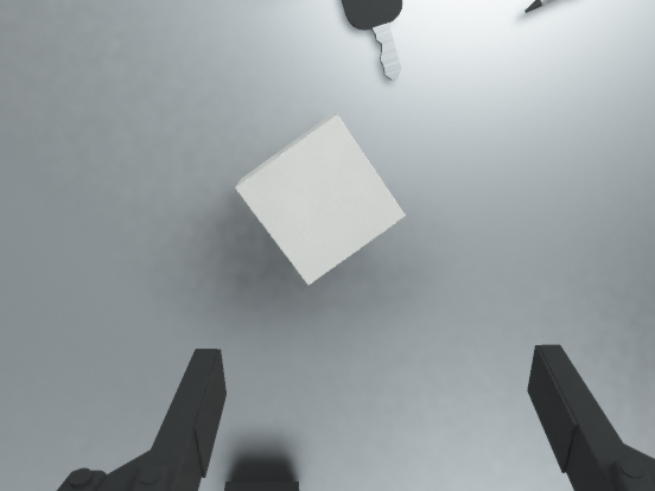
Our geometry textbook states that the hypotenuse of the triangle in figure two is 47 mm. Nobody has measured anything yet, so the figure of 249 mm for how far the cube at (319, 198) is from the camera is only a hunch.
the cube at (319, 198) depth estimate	213 mm.
